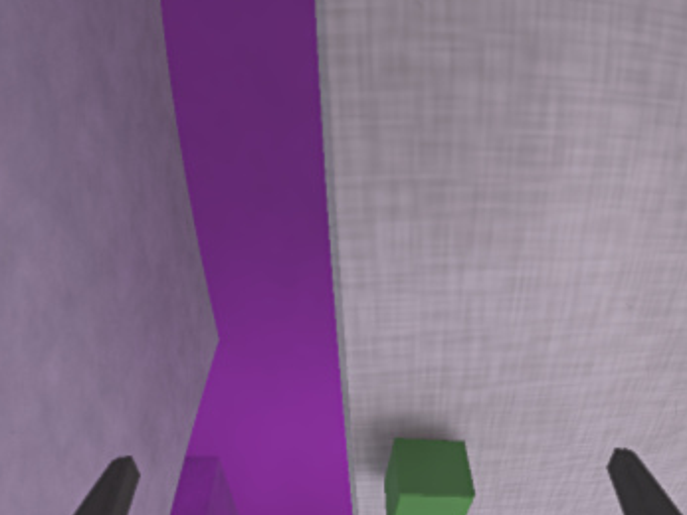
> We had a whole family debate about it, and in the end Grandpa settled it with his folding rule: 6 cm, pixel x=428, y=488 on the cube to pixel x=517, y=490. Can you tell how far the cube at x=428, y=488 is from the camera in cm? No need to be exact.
16 cm from the camera.
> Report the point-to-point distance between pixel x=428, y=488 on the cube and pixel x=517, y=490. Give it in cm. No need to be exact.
The answer is 6 cm.
